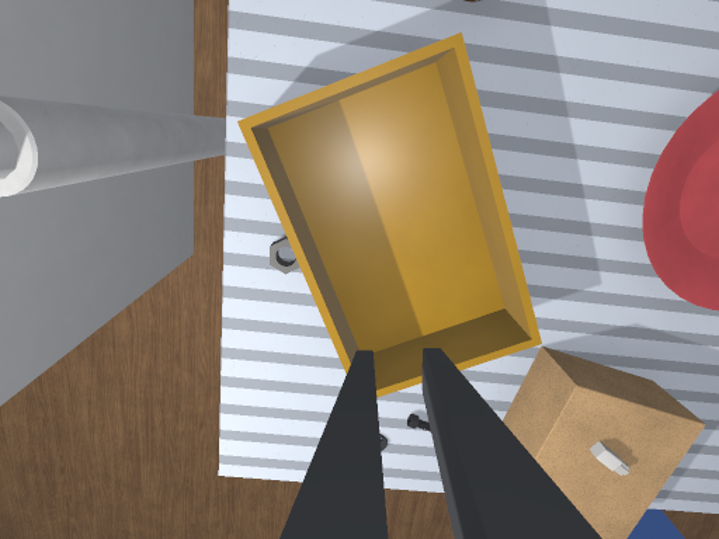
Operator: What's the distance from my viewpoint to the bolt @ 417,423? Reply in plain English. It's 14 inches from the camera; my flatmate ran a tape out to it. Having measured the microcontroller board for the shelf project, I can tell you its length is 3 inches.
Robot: It's 14 inches, as stated.
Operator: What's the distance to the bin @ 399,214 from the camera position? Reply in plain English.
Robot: 12.2 inches from the camera.
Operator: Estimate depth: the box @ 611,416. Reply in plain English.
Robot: 11.9 inches.
